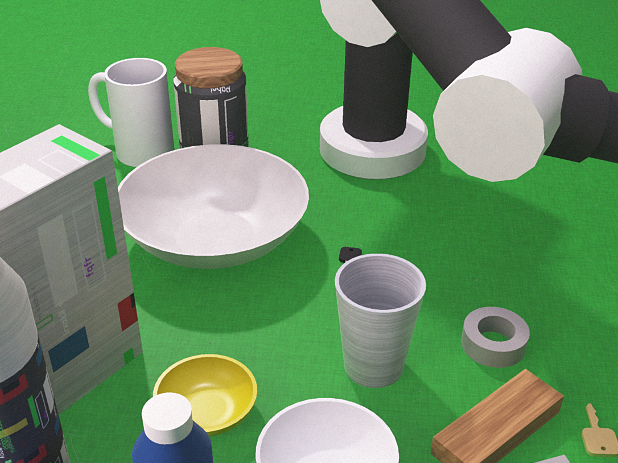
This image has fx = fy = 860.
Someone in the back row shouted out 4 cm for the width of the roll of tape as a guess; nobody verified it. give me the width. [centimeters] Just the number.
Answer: 5.4
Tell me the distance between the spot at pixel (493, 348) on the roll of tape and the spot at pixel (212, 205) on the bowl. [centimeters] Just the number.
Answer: 33.7
